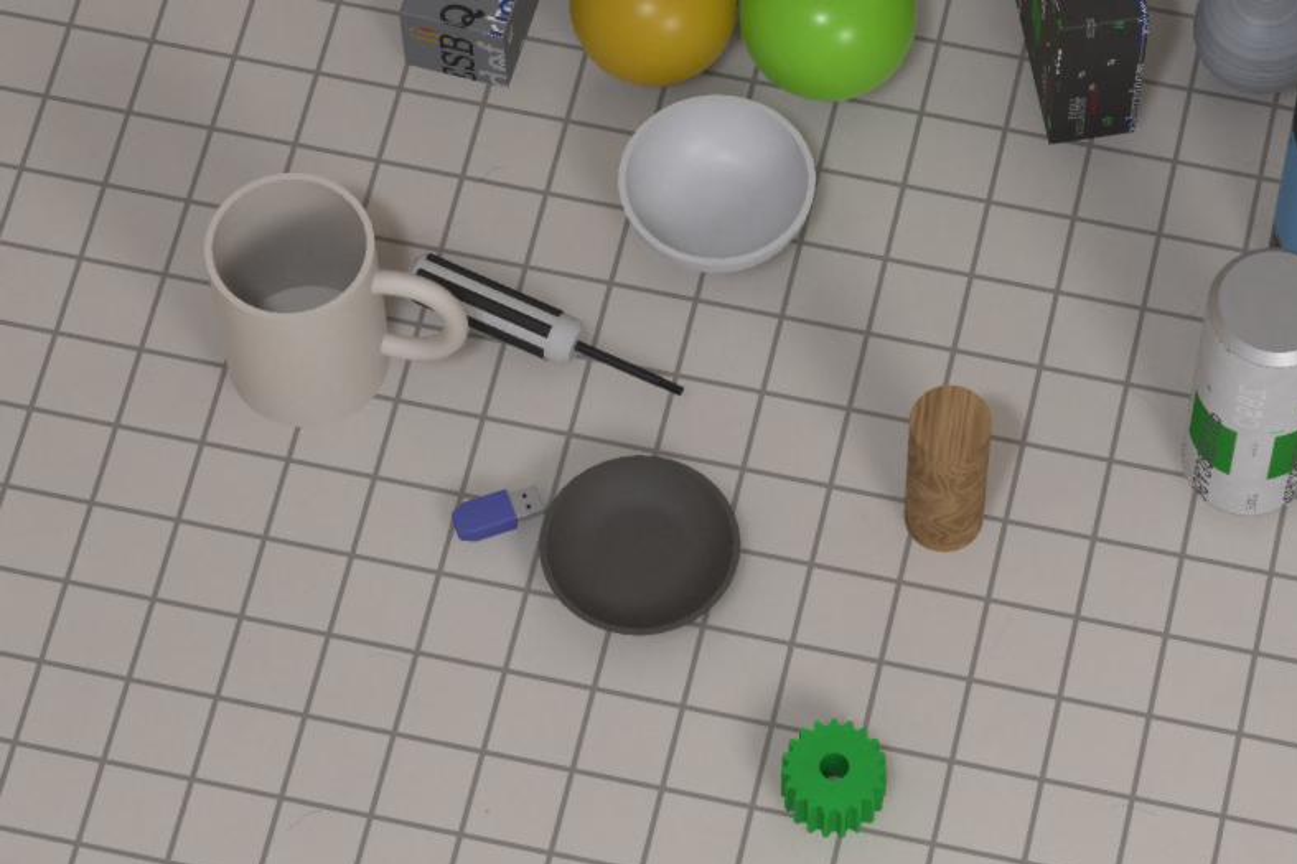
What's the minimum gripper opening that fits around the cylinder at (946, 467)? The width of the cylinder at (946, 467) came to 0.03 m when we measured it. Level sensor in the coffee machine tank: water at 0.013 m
0.03 m.

